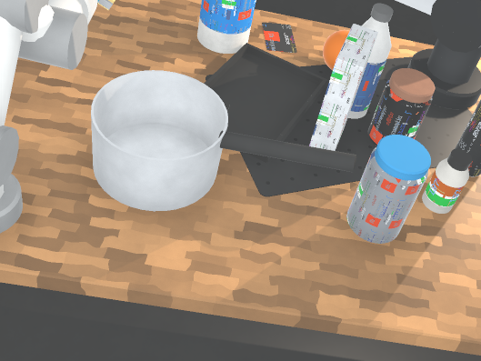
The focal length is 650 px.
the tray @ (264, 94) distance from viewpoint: 1035 millimetres.
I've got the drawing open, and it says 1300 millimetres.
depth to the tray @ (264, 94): 1300 millimetres.
